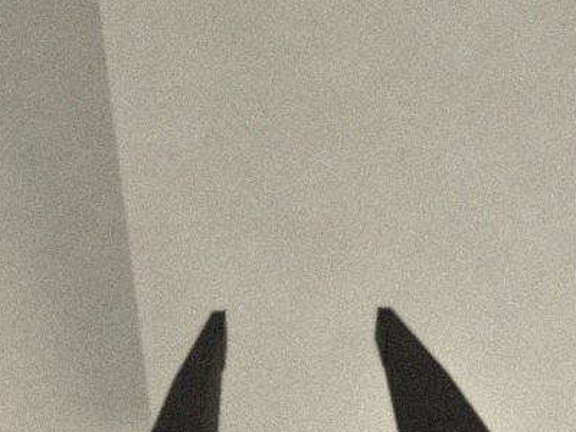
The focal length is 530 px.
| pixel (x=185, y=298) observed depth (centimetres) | 29 |
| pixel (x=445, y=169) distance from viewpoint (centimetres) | 26 |
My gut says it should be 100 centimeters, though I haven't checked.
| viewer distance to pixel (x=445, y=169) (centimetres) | 26 |
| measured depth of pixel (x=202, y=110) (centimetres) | 24 |
